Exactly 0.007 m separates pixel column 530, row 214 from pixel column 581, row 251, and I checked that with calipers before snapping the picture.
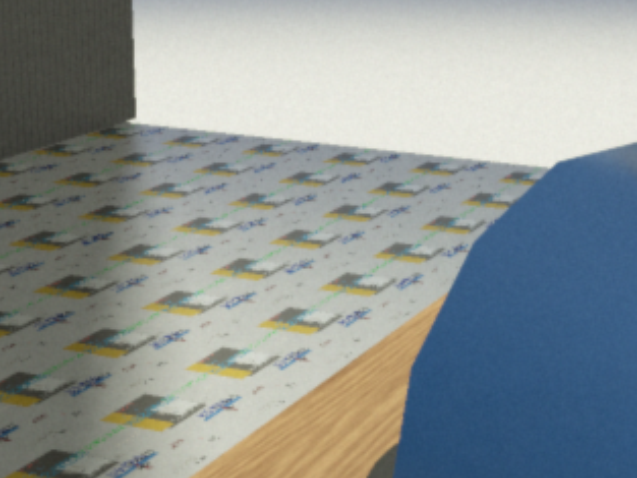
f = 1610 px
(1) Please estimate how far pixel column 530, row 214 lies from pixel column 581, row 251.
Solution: 0.007 m
